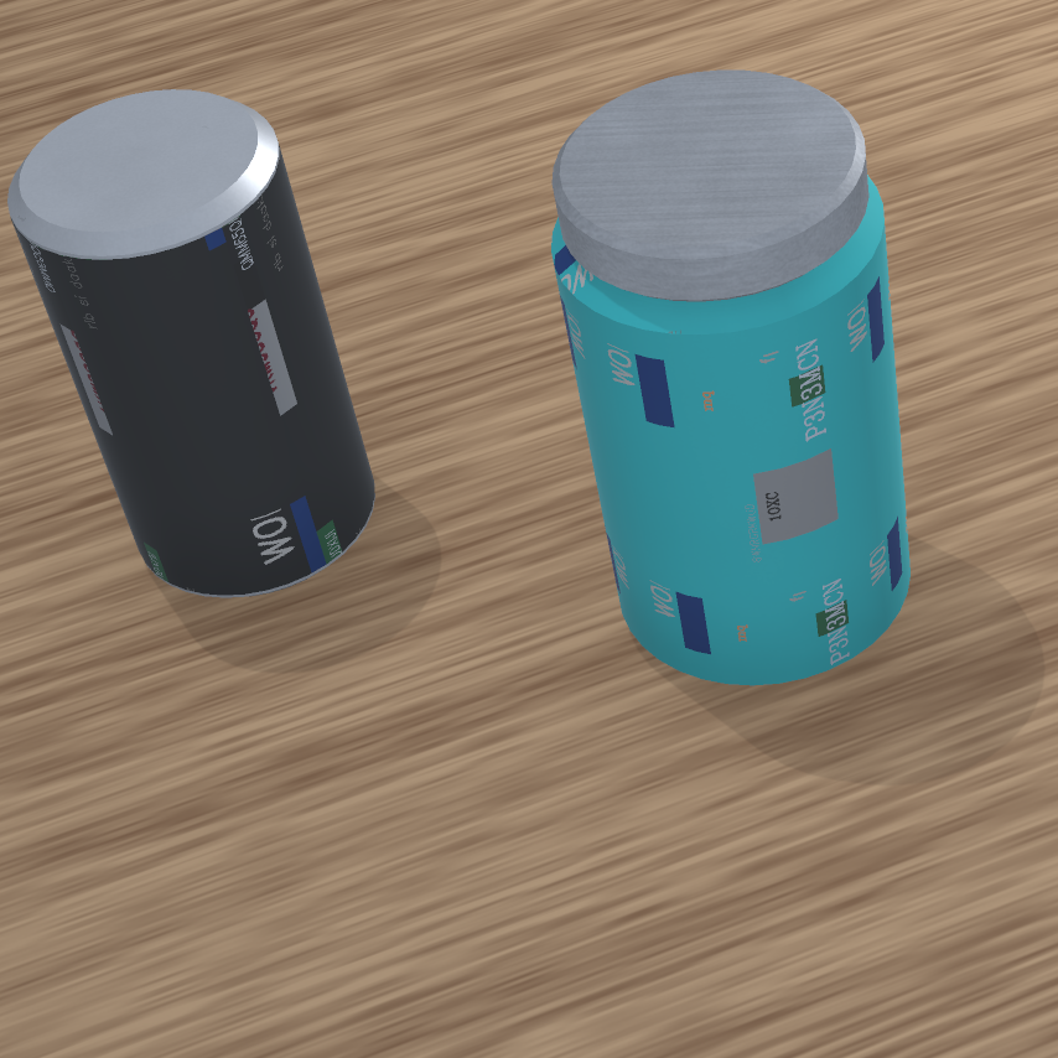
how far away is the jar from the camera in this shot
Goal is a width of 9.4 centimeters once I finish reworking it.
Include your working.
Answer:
Real size ≈ 7.3 cm
Edges: (579, 389), (895, 366)
Size in pixels = sqrt((895 - 579)^2 + (389 - 366)^2) = 317 px
Focal length ≈ 2420 px
Depth = focal length * real size / size in pixels = 2420 * 7.3 / 317 = 55.7 cm
